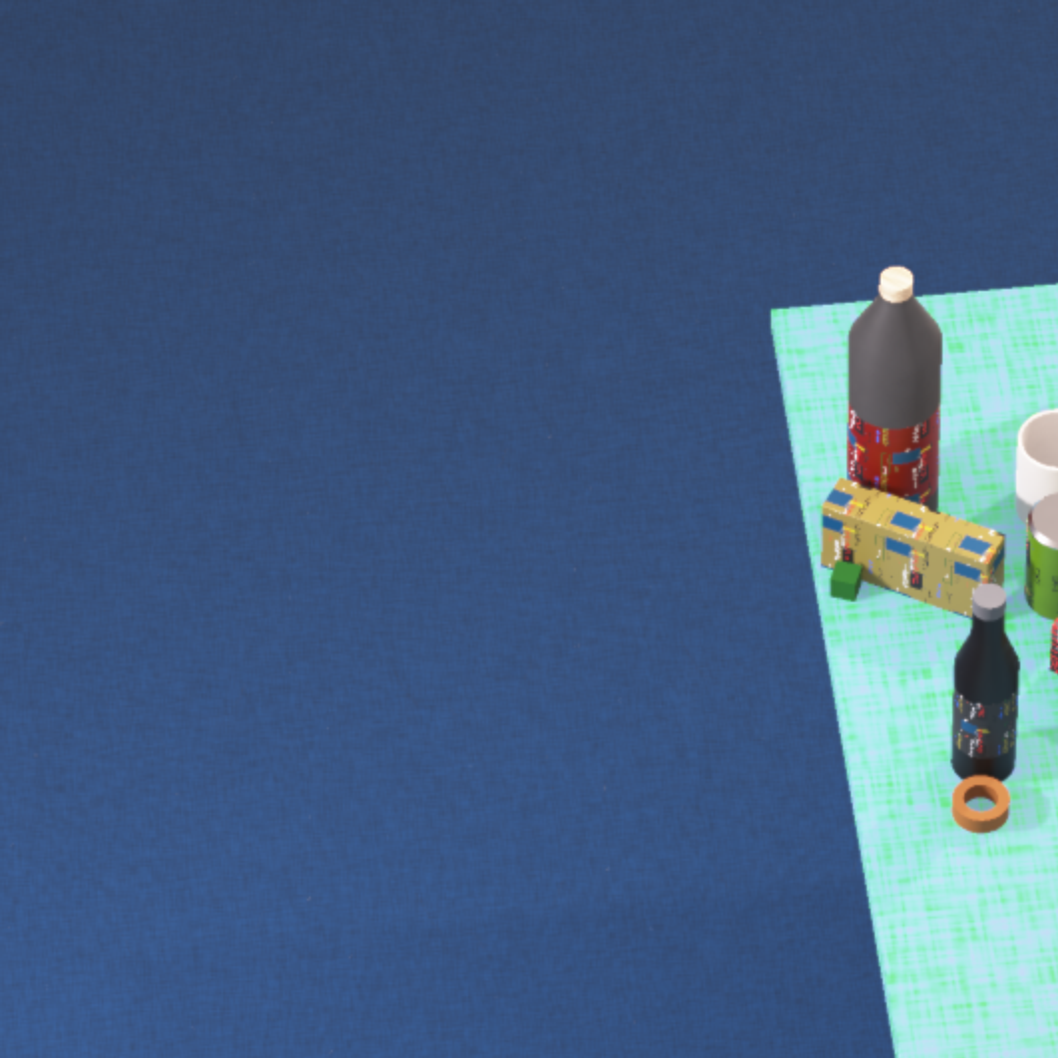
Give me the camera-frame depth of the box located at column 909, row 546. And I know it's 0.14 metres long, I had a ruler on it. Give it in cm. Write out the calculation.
Physical size: about 14.0 cm (as stated)
Edges: (821, 518), (1002, 581)
Apparent size = sqrt((1002 - 821)^2 + (581 - 518)^2) = 192 px
Focal length: about 5830 px
Depth = focal length * physical size / apparent size = 5830 * 14.0 / 192 = 425.1 cm
